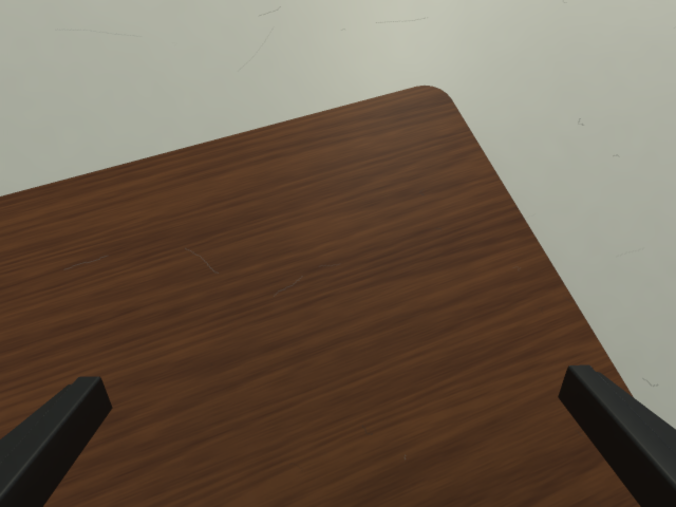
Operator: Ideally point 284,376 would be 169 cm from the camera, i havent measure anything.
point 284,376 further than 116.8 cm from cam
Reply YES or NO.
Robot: NO
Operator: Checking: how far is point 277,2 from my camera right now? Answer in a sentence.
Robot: The camera sees point 277,2 at a depth of 23.5 cm.
